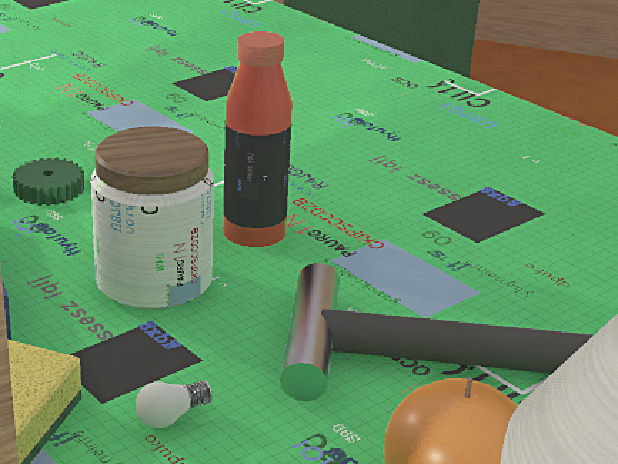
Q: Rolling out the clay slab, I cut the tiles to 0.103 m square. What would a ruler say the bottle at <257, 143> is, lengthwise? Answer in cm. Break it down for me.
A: Depth ≈ 79.6 cm
Edge pixels: (253, 246), (262, 32)
Span in the image = √((262 − 253)² + (246 − 32)²) = 214 px
Focal length ≈ 1190 px
True span = depth × span in the image ÷ focal length = 79.6 × 214 ÷ 1190 = 14.3 cm
